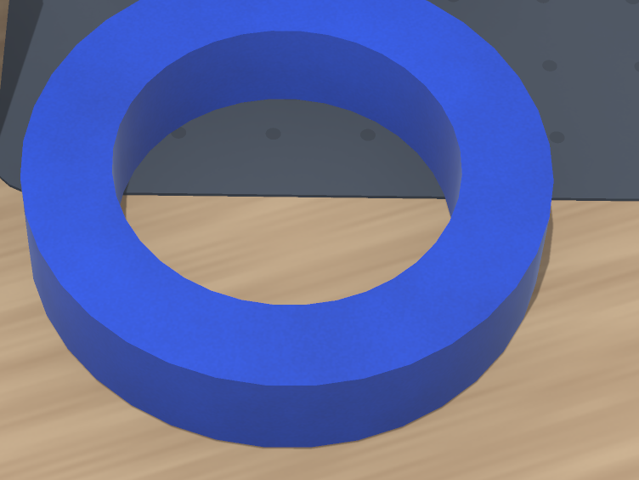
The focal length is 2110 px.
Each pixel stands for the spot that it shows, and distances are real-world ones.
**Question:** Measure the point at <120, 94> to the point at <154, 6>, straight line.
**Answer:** 27 mm or so.

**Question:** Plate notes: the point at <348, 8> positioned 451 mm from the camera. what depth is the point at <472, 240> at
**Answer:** That's 416 mm.

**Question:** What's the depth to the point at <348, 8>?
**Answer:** Depth: 451 mm.

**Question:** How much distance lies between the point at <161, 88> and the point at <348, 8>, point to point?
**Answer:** I get 44 mm.

